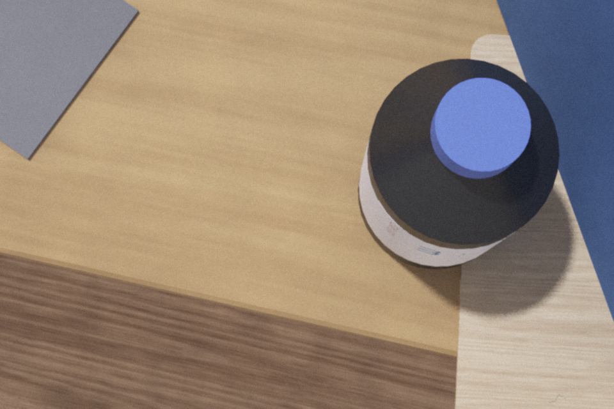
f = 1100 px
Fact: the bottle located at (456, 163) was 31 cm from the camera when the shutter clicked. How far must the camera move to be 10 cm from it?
21 cm
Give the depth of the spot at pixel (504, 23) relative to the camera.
44.6 cm
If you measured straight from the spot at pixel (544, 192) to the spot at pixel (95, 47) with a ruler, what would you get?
19.7 cm
